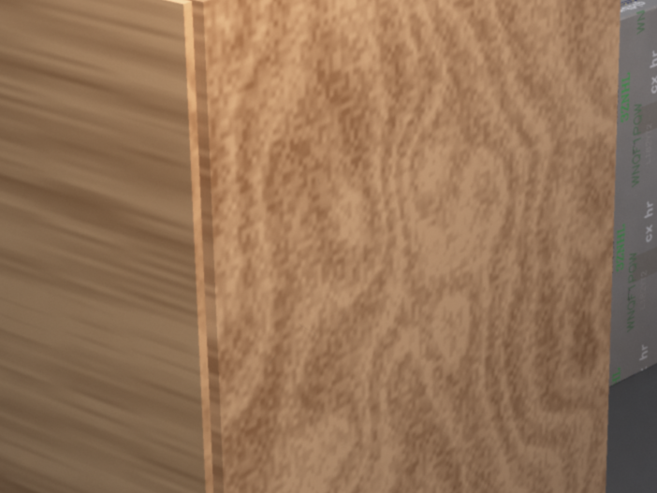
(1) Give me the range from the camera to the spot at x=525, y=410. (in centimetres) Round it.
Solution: ~86 cm
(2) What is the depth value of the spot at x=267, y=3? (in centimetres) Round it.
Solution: ~69 cm
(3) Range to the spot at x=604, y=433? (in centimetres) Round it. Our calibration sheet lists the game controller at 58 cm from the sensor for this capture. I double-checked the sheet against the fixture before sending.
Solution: ~91 cm
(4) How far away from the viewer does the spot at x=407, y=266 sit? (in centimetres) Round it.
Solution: ~78 cm
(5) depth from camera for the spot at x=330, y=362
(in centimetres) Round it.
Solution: ~76 cm
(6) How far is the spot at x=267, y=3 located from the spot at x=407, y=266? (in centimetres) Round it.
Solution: ~13 cm
